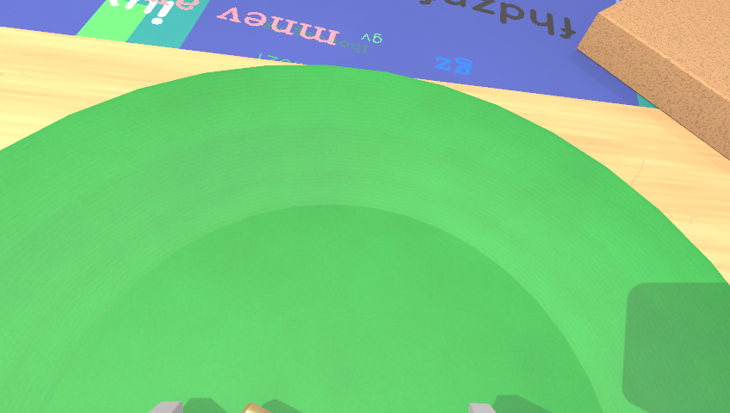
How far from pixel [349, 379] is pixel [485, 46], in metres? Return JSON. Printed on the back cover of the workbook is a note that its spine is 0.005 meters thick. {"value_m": 0.179}
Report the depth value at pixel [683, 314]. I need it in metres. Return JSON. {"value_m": 0.152}
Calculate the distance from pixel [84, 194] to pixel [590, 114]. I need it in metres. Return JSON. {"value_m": 0.209}
